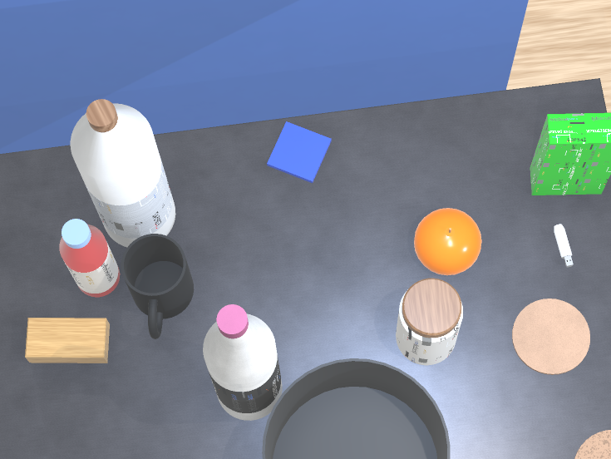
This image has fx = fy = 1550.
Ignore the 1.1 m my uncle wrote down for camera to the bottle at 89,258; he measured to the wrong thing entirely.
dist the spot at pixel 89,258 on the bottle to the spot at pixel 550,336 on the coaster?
Straight line: 0.54 m.
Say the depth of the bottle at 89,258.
It's roughly 1.7 m from the lens.
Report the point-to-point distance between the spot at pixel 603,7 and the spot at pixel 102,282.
It comes to 1.53 m.
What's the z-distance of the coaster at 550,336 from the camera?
Around 1.79 m.
